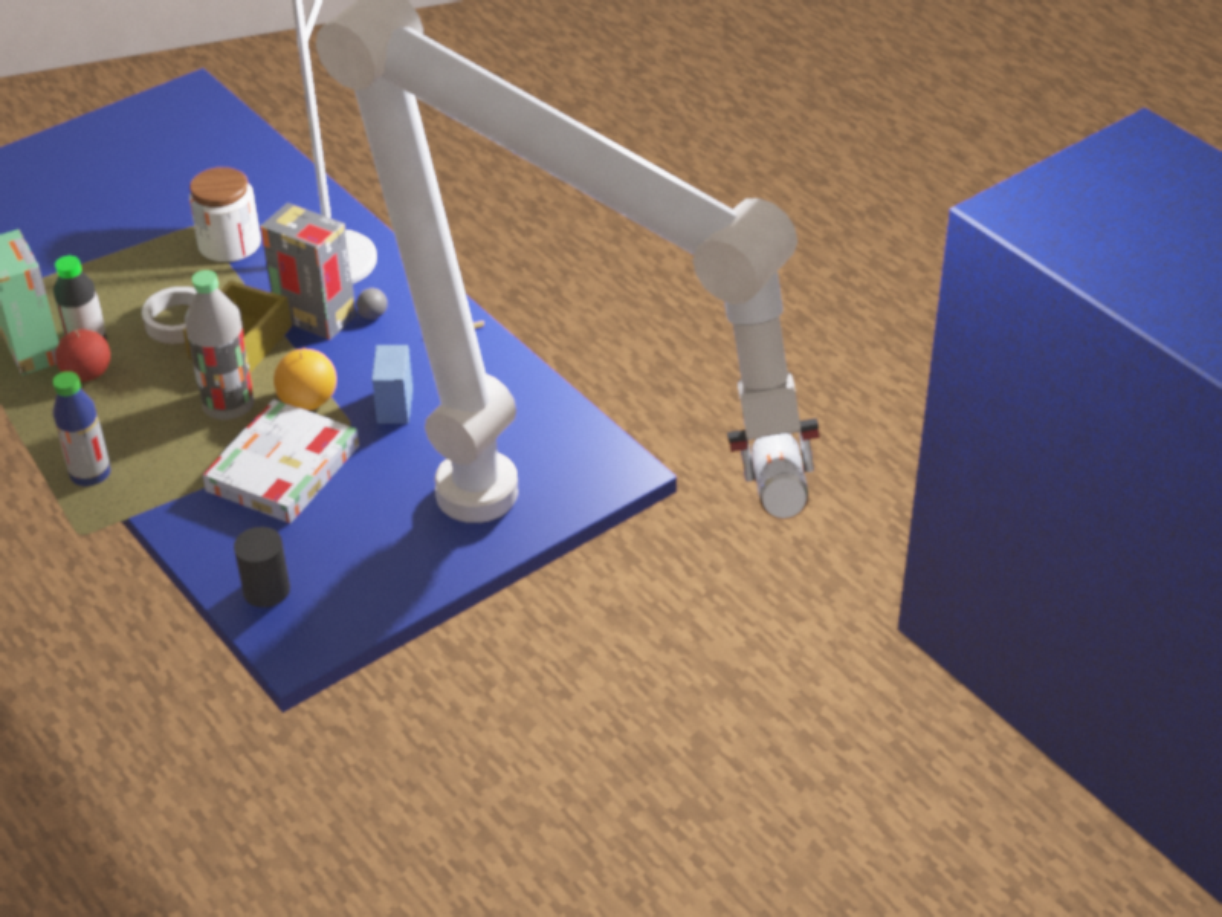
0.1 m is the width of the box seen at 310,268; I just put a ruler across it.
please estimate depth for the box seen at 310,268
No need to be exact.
2.4 m
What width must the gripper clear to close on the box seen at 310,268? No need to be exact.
0.1 m
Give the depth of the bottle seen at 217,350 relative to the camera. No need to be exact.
2.3 m
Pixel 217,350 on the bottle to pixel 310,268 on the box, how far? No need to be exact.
0.2 m
